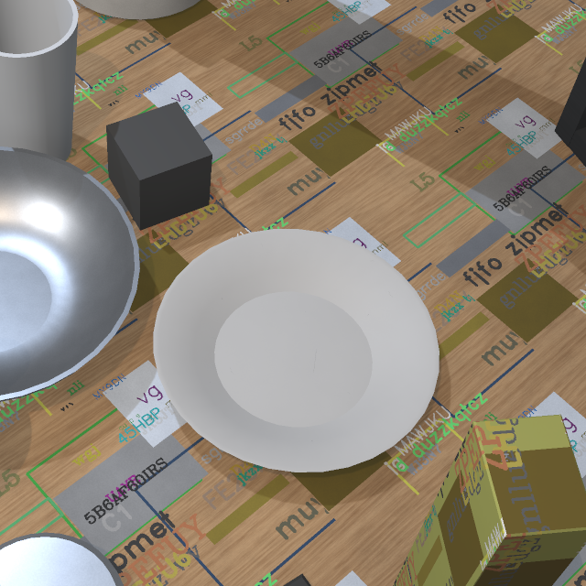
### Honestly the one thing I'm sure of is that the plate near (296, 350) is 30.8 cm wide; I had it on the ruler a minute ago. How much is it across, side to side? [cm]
30.8 cm

